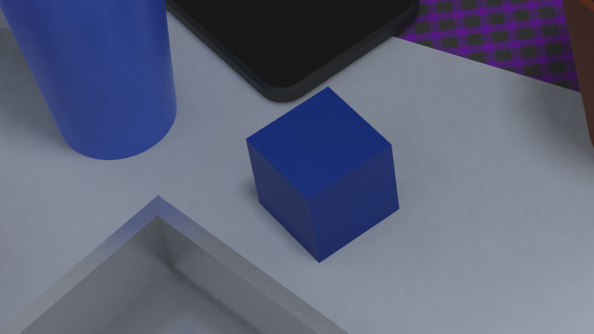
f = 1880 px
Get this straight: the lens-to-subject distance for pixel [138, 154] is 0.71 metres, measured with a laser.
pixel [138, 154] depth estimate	0.71 metres.
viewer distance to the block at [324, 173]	0.65 metres.
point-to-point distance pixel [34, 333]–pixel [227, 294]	0.07 metres.
